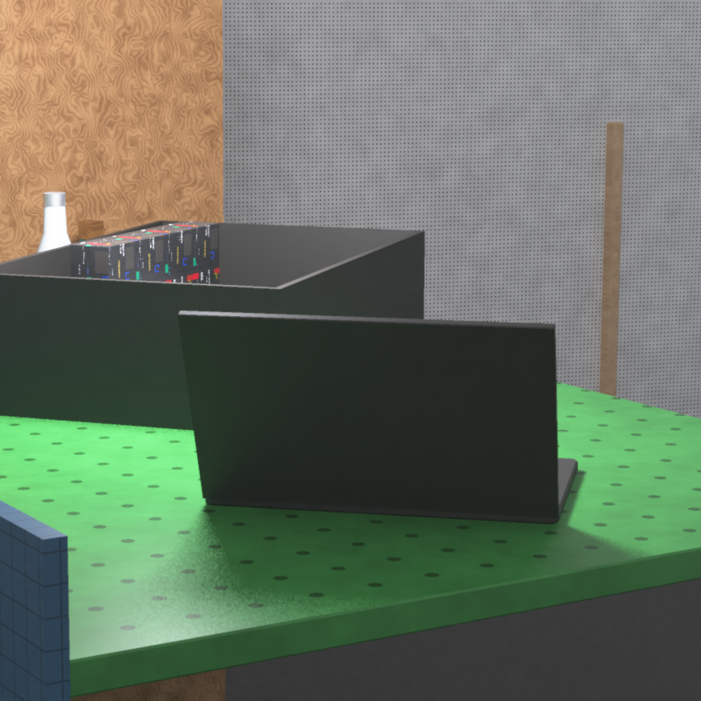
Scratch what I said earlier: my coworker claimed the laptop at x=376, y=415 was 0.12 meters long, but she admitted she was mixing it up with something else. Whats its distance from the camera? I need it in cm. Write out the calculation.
Actual size ≈ 34.9 cm
Edges: (190, 411), (557, 424)
Size in pixels = √((557 - 190)² + (424 - 411)²) = 367 px
Focal length ≈ 2070 px
Distance from the camera = focal length · actual size / size in pixels = 2070 · 34.9 / 367 = 196.8 cm
